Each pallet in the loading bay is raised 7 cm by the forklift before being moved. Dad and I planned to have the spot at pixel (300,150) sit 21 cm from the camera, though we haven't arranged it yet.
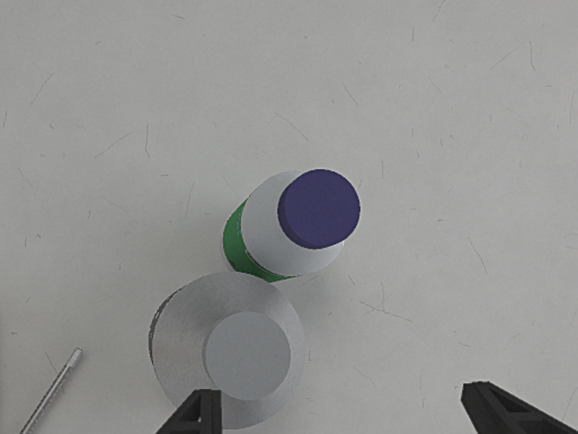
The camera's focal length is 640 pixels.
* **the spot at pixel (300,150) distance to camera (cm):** 39
